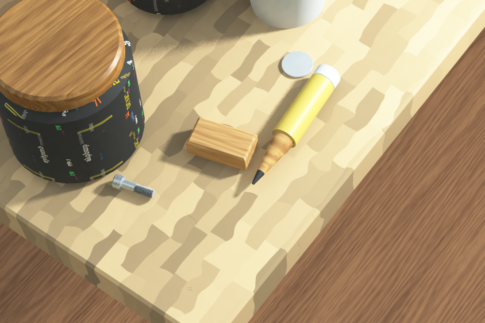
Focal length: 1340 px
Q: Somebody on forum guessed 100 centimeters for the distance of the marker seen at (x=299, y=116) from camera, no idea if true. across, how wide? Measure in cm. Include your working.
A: Depth: about 85.8 cm
Edge pixels: (281, 118), (303, 133)
Apparent size = sqrt((303 - 281)^2 + (133 - 118)^2) = 27 px
True size = depth * apparent size / focal length = 85.8 * 27 / 1340 = 1.7 cm
